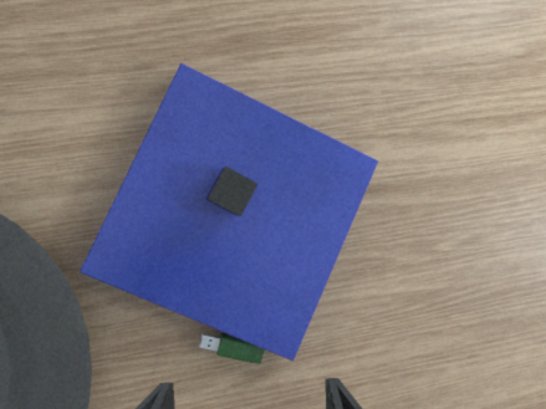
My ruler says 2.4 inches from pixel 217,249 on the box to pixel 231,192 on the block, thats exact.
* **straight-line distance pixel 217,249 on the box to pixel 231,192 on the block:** 2.4 inches
